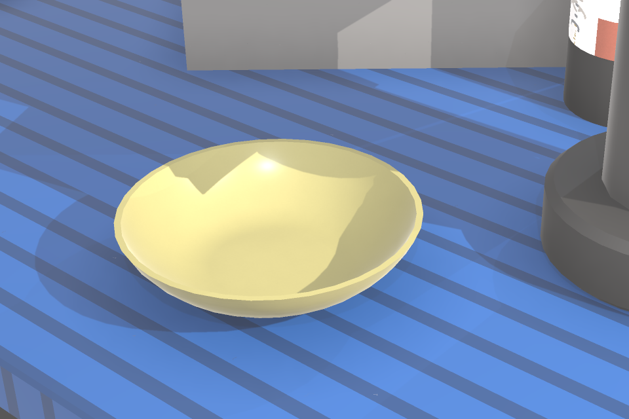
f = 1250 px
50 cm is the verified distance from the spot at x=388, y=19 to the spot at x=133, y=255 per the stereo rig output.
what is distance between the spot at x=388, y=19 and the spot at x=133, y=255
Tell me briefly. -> According to the information above, 50 cm.
